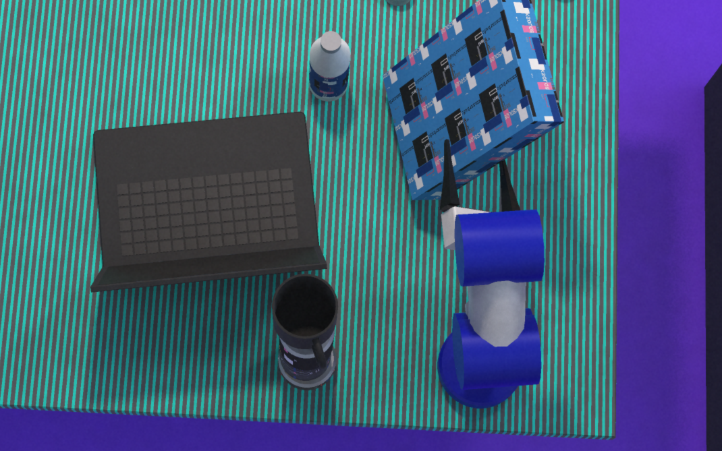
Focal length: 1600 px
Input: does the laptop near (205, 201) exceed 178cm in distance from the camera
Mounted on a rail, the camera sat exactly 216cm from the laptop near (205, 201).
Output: Yes
